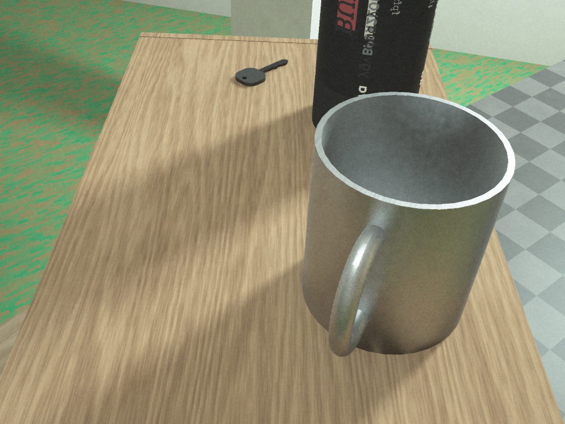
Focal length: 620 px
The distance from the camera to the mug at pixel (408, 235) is 26 cm.
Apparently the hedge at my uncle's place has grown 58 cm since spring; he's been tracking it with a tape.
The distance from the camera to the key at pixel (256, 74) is 51 cm.
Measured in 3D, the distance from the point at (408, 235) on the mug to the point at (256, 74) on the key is 29 cm.
